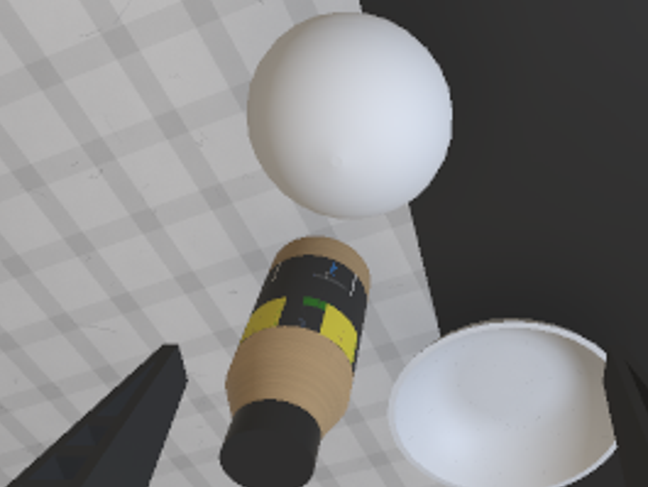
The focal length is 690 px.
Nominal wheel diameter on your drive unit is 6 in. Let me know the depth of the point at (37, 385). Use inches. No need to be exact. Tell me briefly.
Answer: Its depth is about 15 in.
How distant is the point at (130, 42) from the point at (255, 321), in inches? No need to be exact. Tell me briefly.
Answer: roughly 4 in
